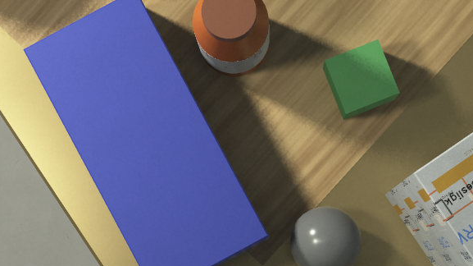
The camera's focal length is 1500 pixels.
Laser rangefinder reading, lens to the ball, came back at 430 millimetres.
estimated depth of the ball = 430 millimetres
